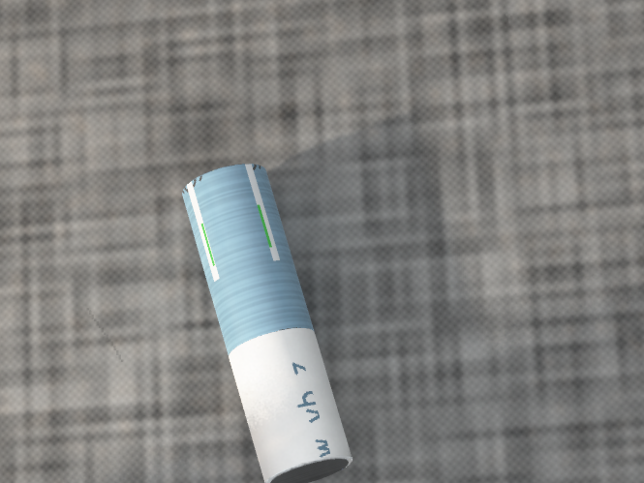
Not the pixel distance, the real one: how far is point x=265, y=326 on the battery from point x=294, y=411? around 1.9 centimeters
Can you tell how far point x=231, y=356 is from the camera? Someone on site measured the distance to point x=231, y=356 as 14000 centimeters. That 14000 centimeters doesn't fit this picture. I'd estimate 52.6 centimeters.
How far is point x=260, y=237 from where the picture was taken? around 52.8 centimeters
